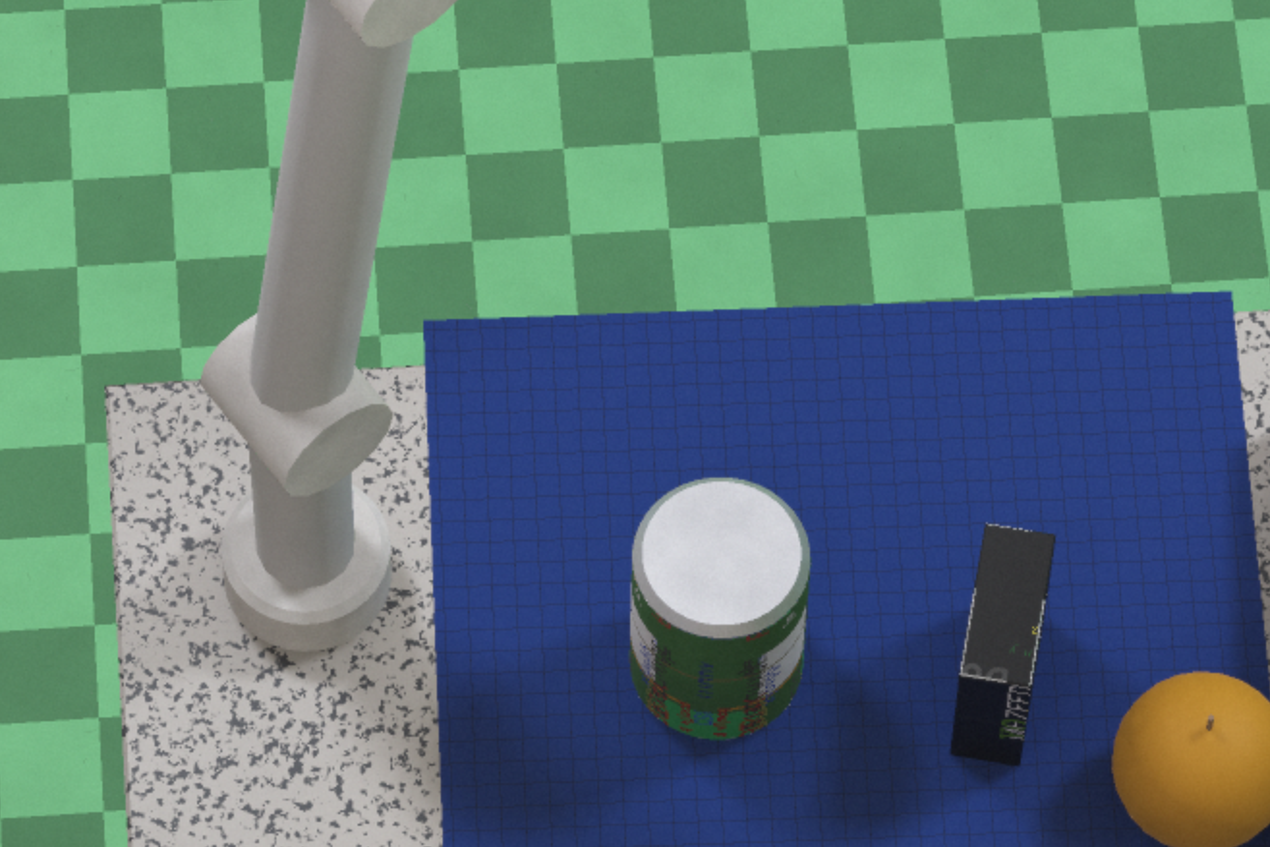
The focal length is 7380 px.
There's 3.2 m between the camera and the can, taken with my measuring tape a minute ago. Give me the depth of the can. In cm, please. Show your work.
Distance = 320.0 cm (your figure)
So the depth is 320.0 cm.
